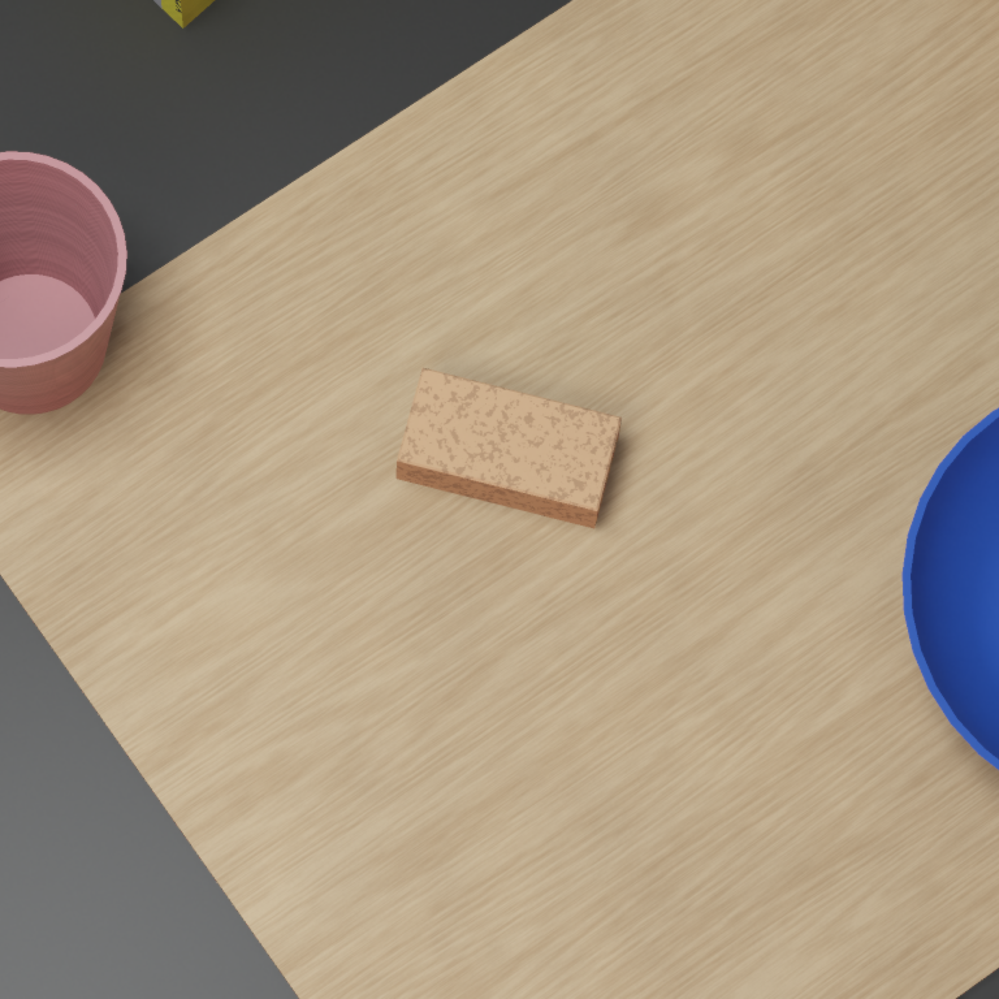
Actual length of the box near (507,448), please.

0.07 m

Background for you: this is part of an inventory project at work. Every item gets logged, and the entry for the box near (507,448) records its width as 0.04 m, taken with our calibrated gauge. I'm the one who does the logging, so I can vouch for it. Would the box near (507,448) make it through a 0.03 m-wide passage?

No

